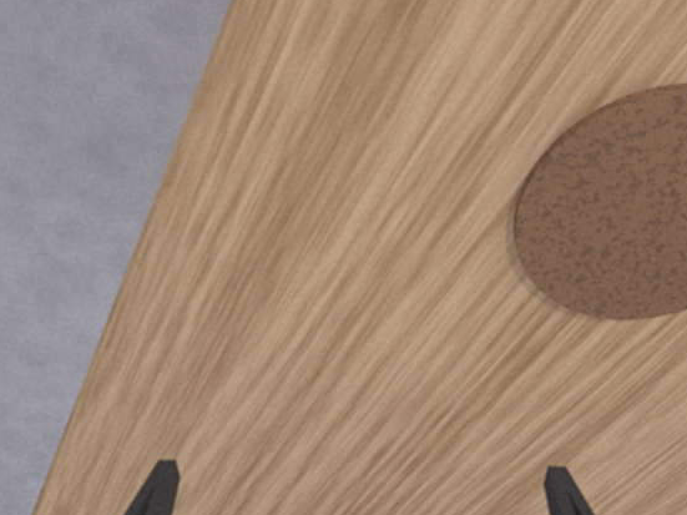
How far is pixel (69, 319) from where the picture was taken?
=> Depth: 1.473 m.
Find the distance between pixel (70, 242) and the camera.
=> 1.342 m.
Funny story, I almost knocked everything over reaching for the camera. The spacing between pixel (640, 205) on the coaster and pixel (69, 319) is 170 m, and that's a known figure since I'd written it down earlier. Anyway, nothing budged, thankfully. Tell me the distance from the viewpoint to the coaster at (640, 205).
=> That's 0.252 m.
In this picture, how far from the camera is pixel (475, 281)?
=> That's 0.281 m.
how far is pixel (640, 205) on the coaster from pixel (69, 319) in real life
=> That 170 m doesn't fit this picture. I'd estimate 1.411 m.
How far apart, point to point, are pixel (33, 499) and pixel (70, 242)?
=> About 0.943 m apart.
